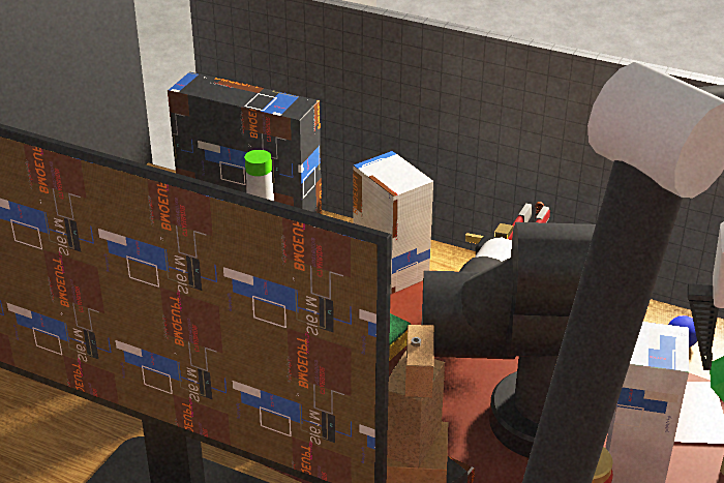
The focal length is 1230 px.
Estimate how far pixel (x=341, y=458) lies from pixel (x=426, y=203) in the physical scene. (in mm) Approx. 543mm.
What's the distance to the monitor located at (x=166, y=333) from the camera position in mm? Approx. 1187mm.
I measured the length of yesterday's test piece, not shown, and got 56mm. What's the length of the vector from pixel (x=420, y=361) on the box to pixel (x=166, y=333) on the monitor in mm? Approx. 254mm.
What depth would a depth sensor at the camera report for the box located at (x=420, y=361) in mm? Approx. 1232mm.
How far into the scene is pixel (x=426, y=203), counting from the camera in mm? Approx. 1635mm.
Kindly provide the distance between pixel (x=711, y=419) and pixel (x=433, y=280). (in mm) Approx. 381mm.
